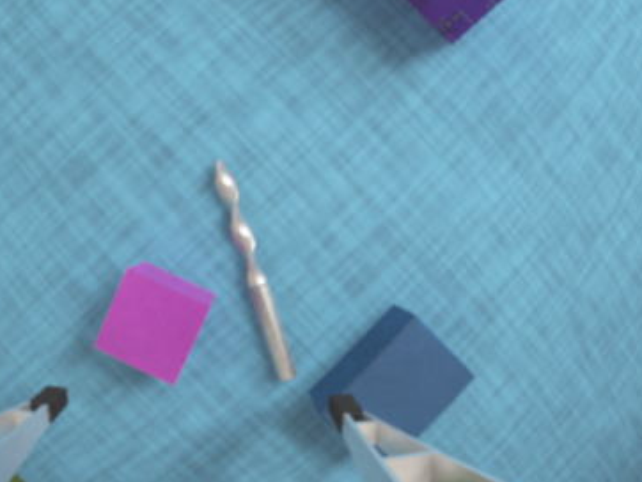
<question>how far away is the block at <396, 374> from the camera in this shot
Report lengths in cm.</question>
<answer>about 18.3 cm</answer>
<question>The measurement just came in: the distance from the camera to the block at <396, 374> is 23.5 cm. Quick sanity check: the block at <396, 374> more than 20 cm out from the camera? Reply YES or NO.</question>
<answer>YES</answer>
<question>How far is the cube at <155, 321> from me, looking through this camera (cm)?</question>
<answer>about 20.9 cm</answer>
